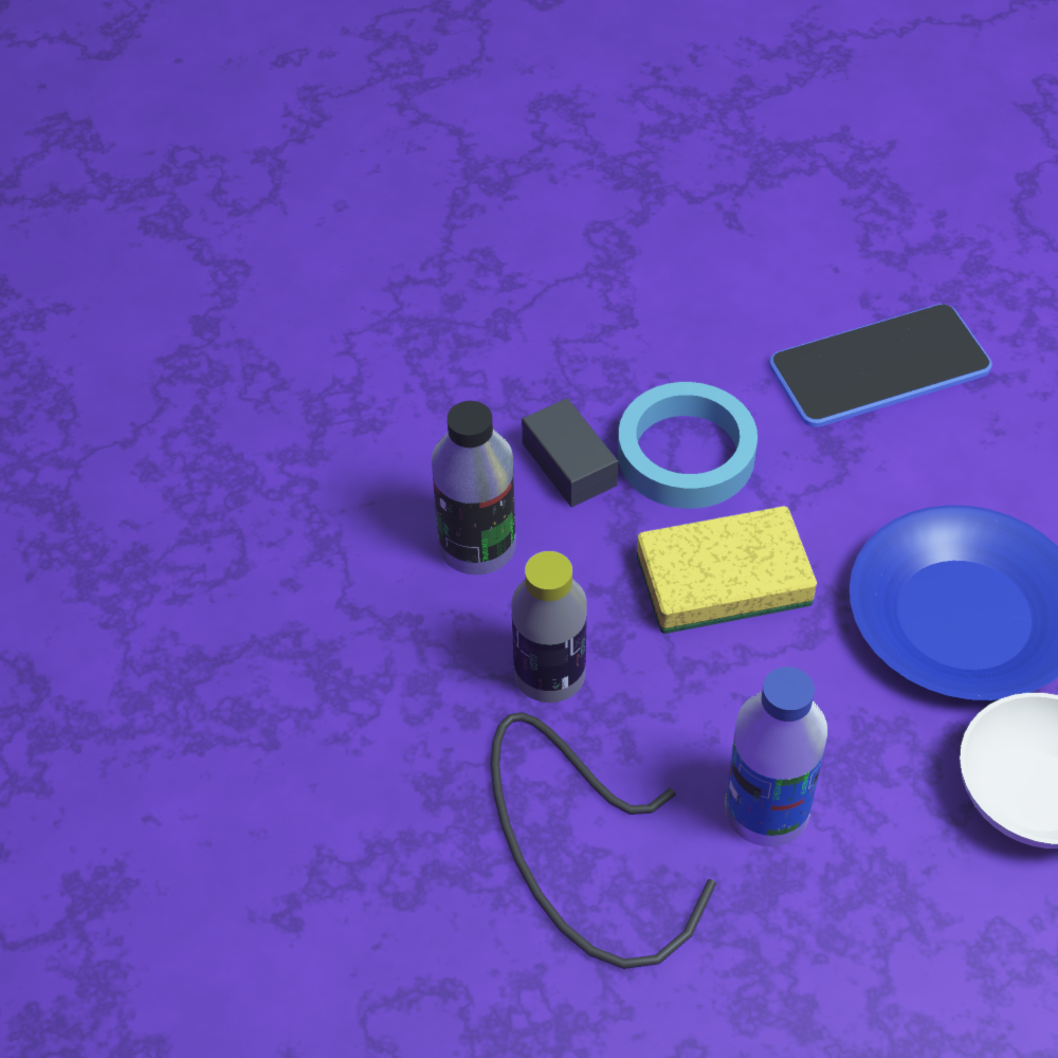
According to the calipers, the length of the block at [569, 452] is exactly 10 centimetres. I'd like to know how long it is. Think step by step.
Real size ≈ 10.0 cm (from the question)
No estimate is needed, so the answer is 10.0 cm.
